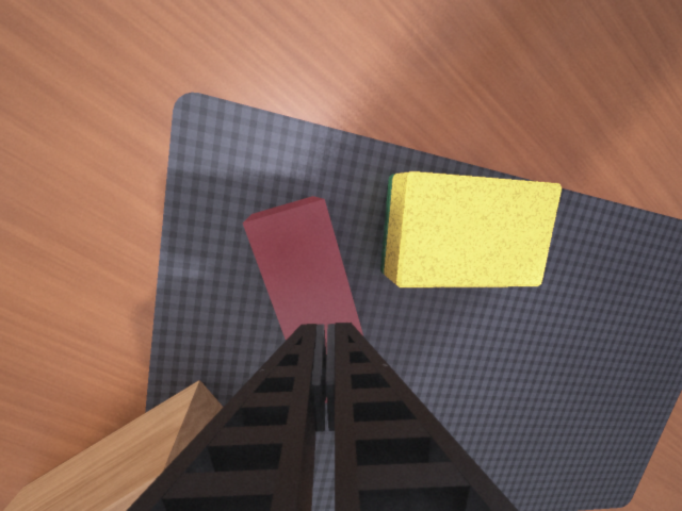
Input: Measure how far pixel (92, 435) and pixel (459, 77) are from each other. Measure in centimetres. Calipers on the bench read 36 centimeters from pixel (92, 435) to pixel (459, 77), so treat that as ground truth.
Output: 36 cm
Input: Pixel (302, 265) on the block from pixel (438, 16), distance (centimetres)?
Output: ~18.7 cm
